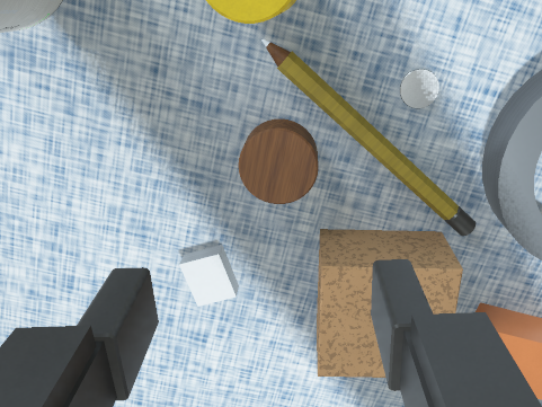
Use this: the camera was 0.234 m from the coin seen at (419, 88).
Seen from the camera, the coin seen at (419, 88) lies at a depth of 0.234 m.
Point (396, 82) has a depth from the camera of 0.236 m.
